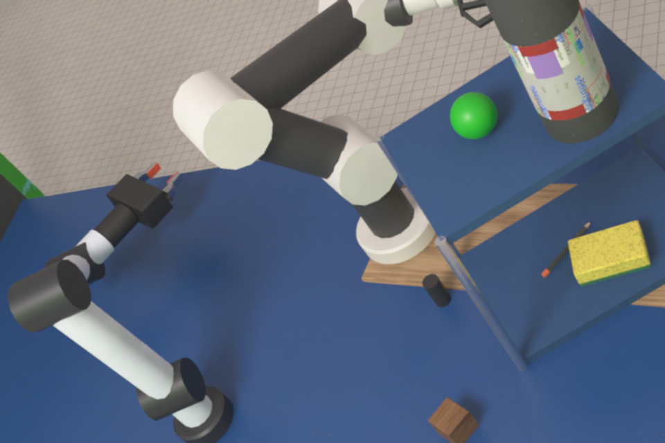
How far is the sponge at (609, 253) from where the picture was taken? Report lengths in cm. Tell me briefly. That's 131.8 centimetres.
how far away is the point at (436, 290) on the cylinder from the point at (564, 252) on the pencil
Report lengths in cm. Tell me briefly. It comes to 18.8 centimetres.
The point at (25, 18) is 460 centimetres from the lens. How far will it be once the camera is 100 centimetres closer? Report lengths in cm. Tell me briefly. That would be 360 centimetres.
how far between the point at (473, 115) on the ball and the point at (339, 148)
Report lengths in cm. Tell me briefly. Straight line: 28.3 centimetres.
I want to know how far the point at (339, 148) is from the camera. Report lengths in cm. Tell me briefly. The depth is 139.7 centimetres.
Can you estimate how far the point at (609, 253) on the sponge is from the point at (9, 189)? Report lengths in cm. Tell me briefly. Straight line: 138.4 centimetres.
